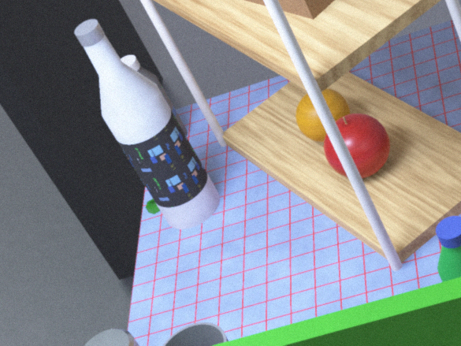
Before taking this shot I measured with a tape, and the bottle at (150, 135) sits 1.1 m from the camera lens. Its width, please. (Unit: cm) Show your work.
Depth = 110.0 cm (your figure)
Edges: (116, 138), (169, 106)
Span in pixels = √((169 - 116)² + (138 - 106)²) = 62 px
Focal length ≈ 1260 px
Actual span = depth · span in pixels / focal length = 110.0 · 62 / 1260 = 5.4 cm
